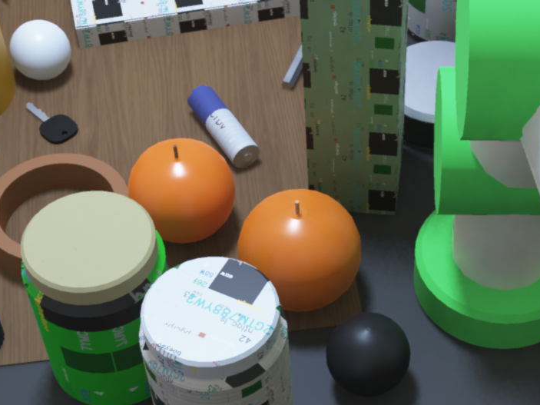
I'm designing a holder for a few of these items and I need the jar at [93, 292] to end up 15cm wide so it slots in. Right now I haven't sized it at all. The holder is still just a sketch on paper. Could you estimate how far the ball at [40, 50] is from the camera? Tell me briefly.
It's about 93cm away.
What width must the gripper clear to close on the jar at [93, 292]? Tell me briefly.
About 7cm.
